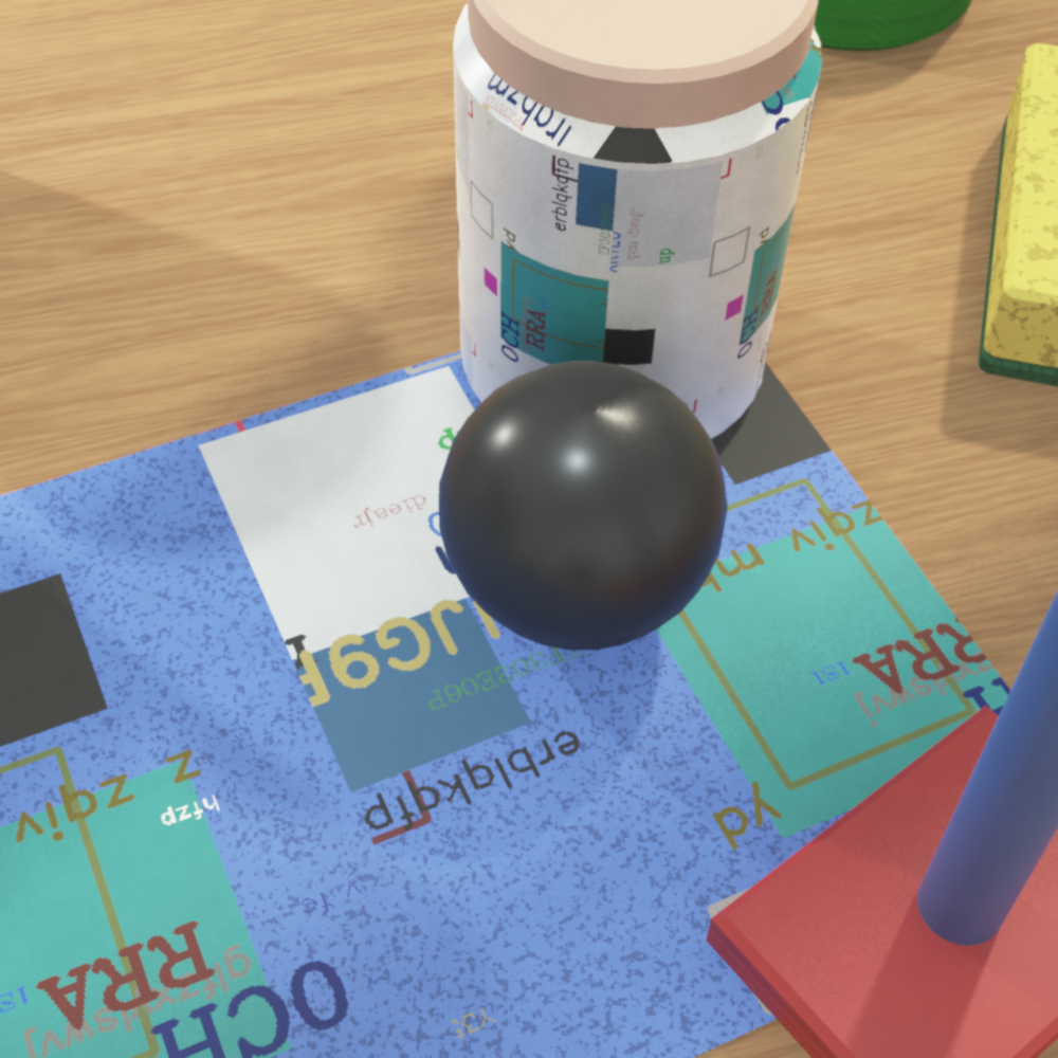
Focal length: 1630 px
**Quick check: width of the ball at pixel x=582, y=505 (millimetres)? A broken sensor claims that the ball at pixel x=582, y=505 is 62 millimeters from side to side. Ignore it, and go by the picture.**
about 64 millimeters

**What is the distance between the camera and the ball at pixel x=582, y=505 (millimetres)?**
about 344 millimeters

